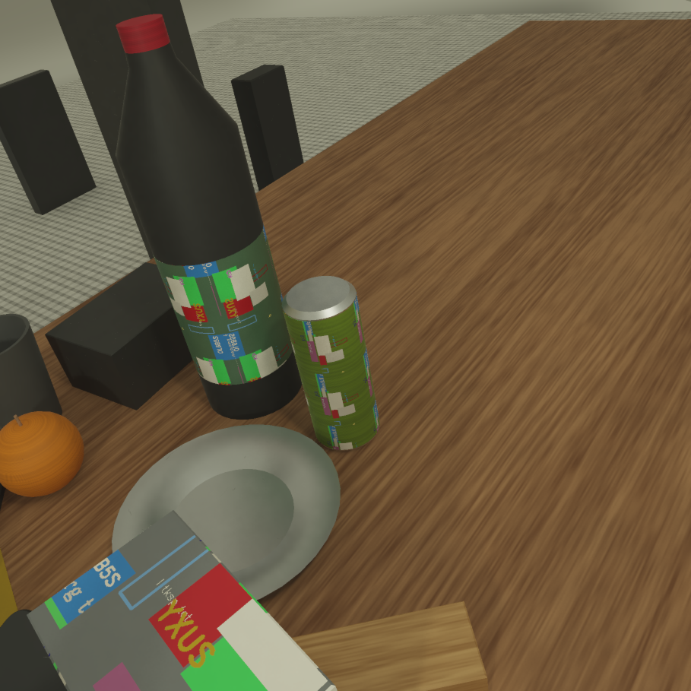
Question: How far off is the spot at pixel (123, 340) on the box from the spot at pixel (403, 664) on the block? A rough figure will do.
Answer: 0.37 m

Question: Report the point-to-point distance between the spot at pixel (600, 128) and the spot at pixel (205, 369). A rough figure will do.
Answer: 0.7 m

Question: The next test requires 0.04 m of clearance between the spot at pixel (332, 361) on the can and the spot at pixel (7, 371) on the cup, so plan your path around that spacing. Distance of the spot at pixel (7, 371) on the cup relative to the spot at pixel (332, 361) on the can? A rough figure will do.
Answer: 0.28 m

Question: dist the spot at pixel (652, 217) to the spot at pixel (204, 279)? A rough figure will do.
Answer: 0.51 m

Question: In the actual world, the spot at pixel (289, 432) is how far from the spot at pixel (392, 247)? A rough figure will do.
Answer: 0.32 m

